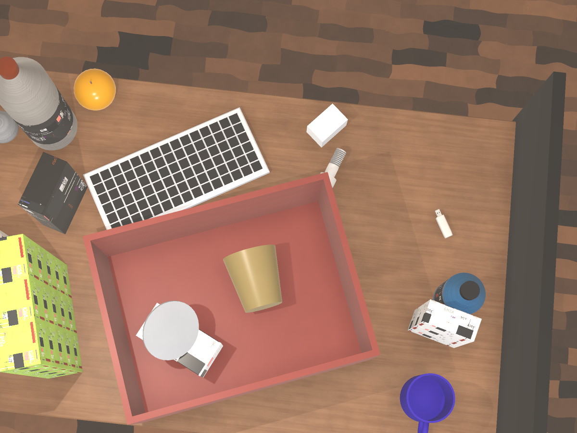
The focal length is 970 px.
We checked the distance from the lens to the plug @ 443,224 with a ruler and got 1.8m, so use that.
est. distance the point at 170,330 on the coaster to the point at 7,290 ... 0.31m.
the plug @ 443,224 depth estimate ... 1.8m.
